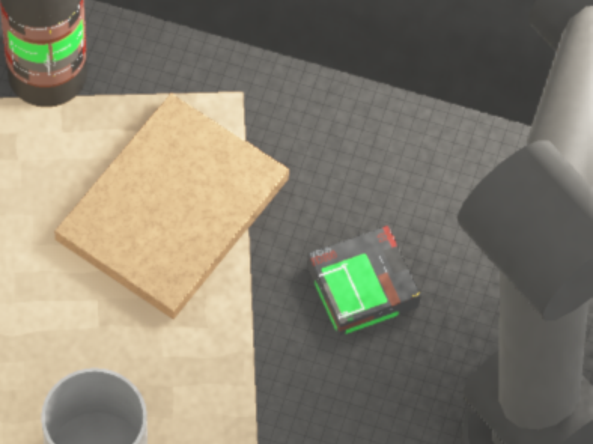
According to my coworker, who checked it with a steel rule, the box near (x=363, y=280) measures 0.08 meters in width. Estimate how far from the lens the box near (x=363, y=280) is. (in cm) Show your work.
Actual size ≈ 8.0 cm, as given
Endpoints: (321, 295), (406, 265)
Apparent size = √((406 - 321)² + (295 - 265)²) = 90 px
Focal length ≈ 2910 px
Depth = focal length · actual size / apparent size = 2910 · 8.0 / 90 = 258.7 cm
